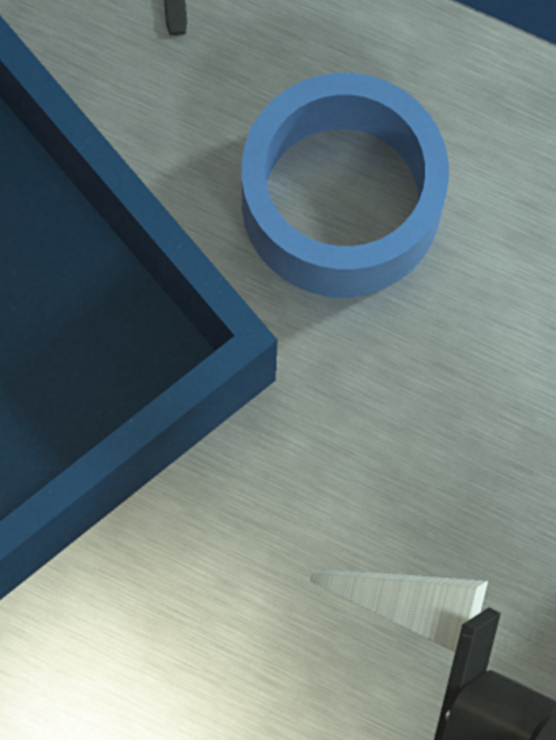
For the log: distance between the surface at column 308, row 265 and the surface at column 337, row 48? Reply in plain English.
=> A straight line from the surface at column 308, row 265 to the surface at column 337, row 48 would be 135 mm long.
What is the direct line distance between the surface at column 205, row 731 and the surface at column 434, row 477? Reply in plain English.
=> As the crow flies, the surface at column 205, row 731 to the surface at column 434, row 477 is 162 mm.
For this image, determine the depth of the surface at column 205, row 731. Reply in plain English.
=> The camera is separated from the surface at column 205, row 731 by 1135 mm.
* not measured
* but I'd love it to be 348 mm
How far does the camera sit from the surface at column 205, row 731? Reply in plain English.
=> The camera depth at the surface at column 205, row 731 is 1135 mm.
